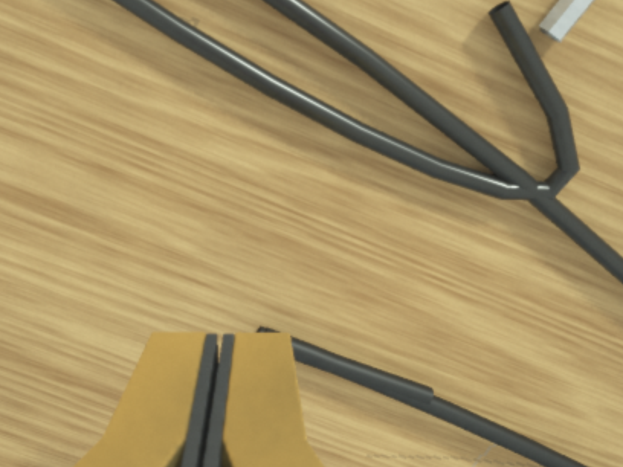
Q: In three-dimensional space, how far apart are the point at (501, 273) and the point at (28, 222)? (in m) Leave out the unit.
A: 0.089
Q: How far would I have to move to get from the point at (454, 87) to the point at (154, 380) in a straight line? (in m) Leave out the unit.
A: 0.069
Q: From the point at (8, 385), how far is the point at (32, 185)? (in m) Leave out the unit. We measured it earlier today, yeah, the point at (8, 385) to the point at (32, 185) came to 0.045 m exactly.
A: 0.045
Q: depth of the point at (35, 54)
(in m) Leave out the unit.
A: 0.115
